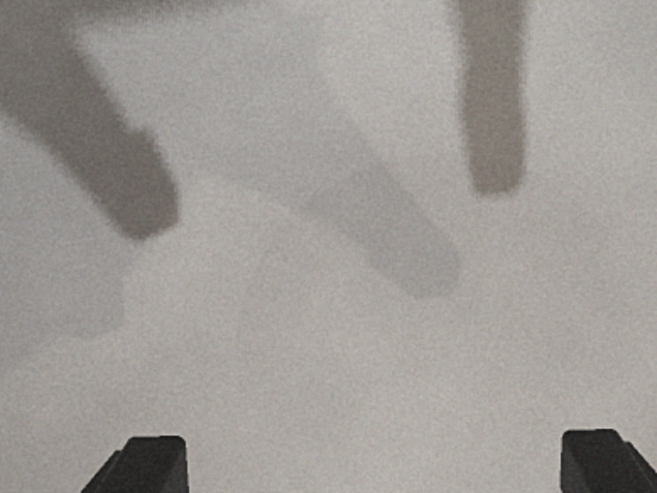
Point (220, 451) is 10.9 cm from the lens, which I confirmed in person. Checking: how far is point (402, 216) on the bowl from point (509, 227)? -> 1.4 cm
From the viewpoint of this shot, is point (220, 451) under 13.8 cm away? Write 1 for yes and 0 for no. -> 1
